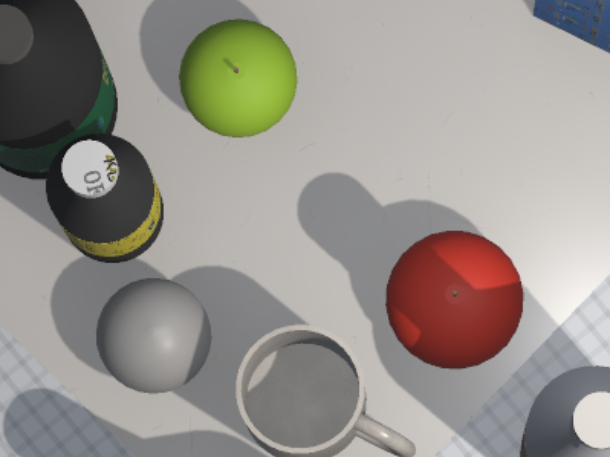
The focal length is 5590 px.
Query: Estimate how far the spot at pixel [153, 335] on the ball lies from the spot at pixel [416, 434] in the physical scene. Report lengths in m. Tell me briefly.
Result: Looks like 0.17 m.
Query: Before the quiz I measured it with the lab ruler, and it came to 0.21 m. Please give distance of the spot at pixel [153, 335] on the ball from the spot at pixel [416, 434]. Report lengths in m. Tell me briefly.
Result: I get 0.21 m.
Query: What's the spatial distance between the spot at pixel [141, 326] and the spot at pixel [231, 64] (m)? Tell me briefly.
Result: Straight line: 0.19 m.
